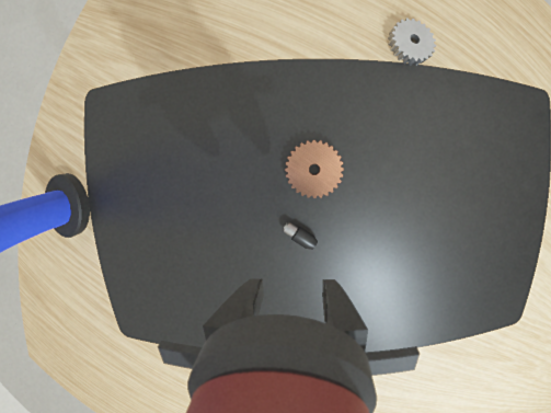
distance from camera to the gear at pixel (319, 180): 10.5 inches
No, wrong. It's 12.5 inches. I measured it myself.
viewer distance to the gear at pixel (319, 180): 12.5 inches
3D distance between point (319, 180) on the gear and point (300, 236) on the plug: 2.8 inches
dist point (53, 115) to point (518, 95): 30.5 inches
